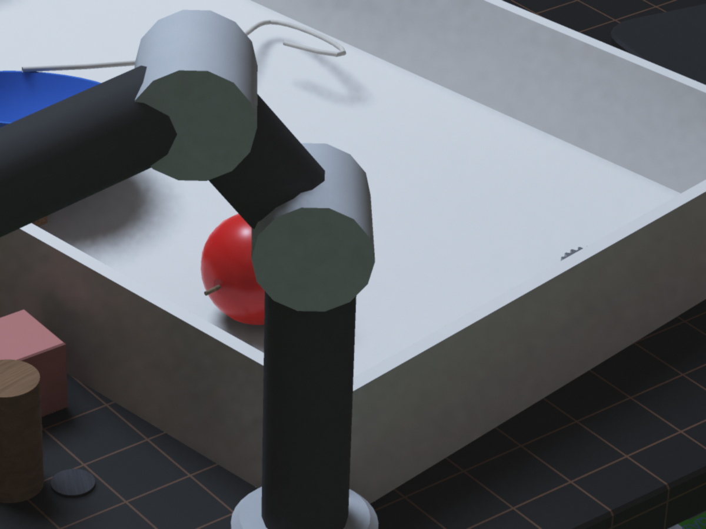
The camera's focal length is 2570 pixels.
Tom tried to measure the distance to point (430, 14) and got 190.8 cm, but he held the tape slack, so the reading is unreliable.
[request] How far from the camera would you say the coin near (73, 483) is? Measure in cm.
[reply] 128.4 cm
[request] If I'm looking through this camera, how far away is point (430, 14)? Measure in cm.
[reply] 164.9 cm
